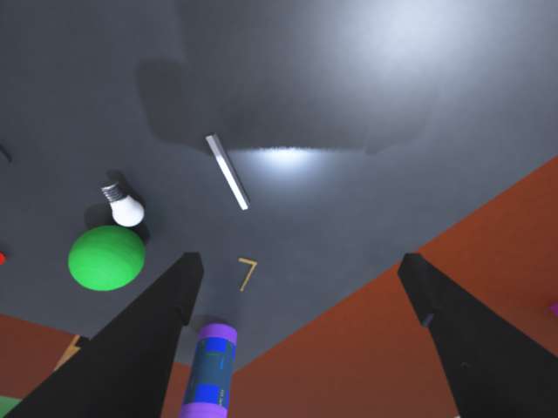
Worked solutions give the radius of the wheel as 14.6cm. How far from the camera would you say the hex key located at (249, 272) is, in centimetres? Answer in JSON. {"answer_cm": 23.2}
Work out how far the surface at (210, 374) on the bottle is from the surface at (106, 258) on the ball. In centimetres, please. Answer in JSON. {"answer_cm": 15.7}
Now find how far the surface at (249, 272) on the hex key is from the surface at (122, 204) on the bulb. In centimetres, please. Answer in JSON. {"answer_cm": 11.6}
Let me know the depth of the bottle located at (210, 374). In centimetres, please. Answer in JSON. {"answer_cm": 24.7}
